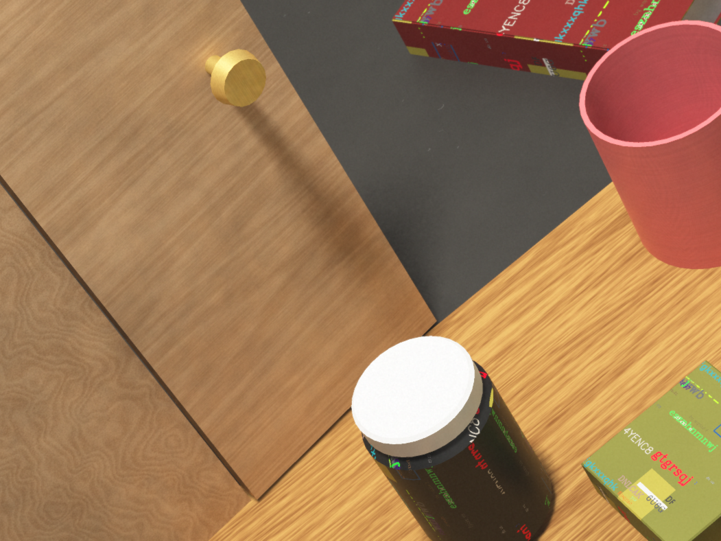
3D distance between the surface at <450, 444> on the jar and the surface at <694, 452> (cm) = 12.2
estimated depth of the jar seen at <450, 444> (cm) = 94
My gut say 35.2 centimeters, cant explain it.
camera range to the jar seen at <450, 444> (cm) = 94
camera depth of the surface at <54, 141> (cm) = 92.3
